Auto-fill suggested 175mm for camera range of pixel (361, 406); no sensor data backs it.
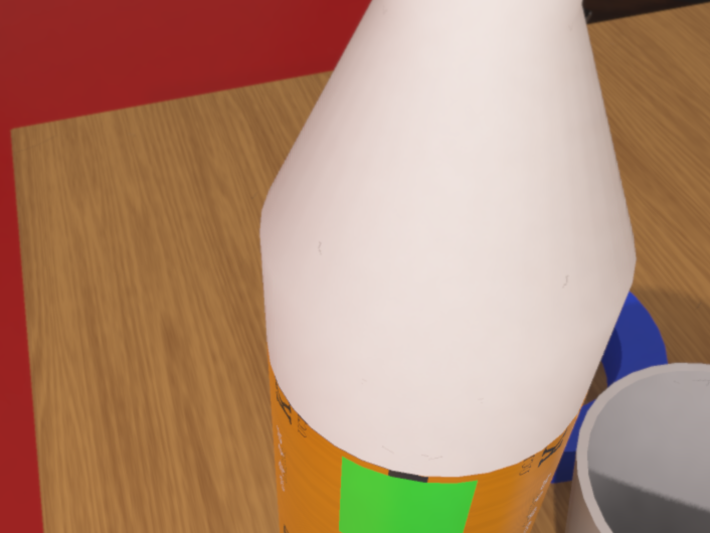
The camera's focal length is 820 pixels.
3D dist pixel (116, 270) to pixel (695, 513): 280mm.
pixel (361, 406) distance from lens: 159mm.
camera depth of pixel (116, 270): 411mm.
